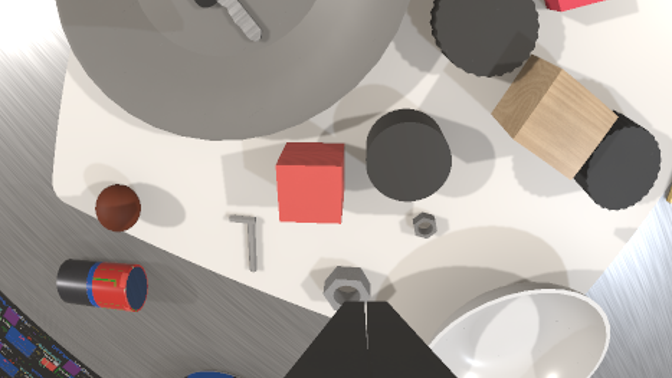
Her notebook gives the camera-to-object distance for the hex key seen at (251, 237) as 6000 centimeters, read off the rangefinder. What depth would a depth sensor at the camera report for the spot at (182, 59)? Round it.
21 centimeters
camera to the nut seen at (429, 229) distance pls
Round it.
25 centimeters
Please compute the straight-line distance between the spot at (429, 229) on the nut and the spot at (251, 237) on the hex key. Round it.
11 centimeters
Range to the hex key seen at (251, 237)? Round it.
I think there's been a mix-up: it looks like 26 centimeters, not 6000 centimeters.
